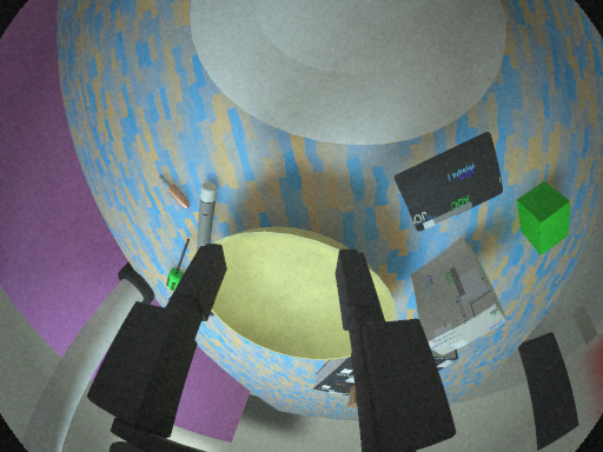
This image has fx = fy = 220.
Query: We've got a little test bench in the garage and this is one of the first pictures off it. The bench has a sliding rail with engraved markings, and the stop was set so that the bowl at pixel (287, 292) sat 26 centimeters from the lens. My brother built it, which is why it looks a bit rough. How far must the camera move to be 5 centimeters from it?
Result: 21 centimeters
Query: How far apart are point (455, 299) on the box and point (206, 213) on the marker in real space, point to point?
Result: around 24 centimeters
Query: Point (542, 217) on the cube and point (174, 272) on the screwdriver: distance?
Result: around 43.6 centimeters
